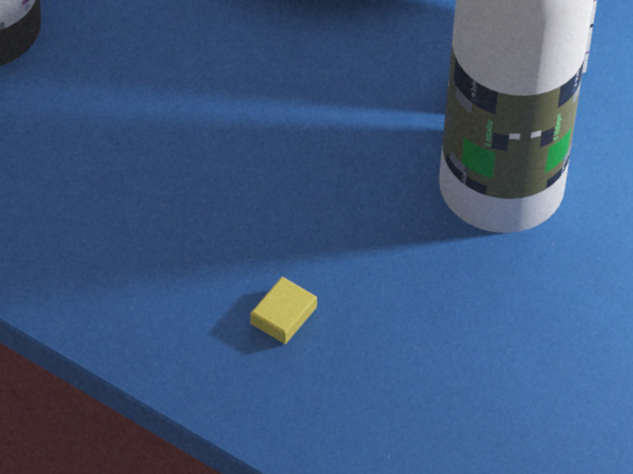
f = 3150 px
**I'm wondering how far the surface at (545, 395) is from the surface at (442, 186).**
Straight-line distance, the surface at (442, 186) to the surface at (545, 395): 0.2 meters.

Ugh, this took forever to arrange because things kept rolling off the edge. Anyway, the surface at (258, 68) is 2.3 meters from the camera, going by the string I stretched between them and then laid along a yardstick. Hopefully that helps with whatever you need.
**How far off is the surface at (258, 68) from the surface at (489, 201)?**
From the surface at (489, 201) to the surface at (258, 68) it is 0.2 meters.

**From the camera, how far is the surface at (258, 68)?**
The z-distance from the camera to the surface at (258, 68) is 2.3 meters.

